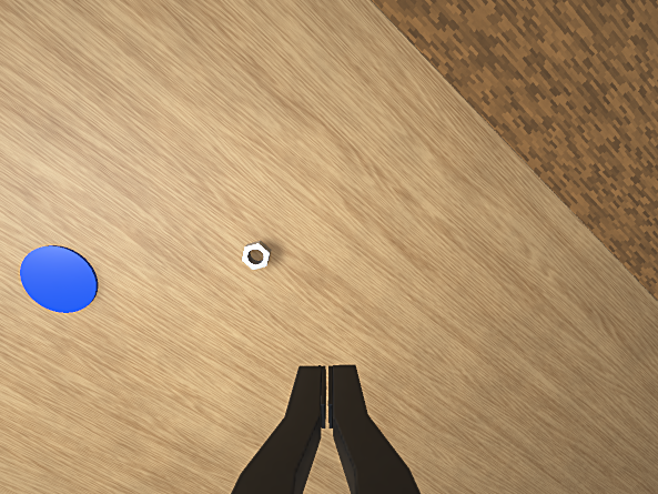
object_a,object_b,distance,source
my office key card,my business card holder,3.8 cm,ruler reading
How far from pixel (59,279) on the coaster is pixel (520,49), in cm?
157.6 cm
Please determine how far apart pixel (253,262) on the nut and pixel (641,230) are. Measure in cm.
183.8 cm
